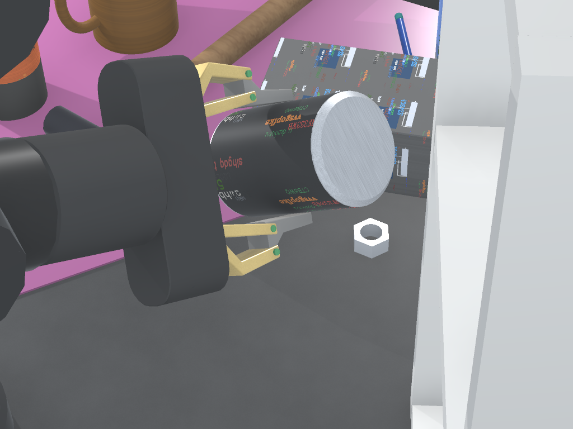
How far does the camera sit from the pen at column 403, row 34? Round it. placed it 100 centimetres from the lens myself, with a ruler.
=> 100 centimetres
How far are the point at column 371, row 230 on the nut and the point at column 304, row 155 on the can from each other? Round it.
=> 17 centimetres
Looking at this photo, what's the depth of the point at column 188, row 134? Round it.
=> 67 centimetres
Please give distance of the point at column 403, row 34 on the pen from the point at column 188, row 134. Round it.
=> 37 centimetres
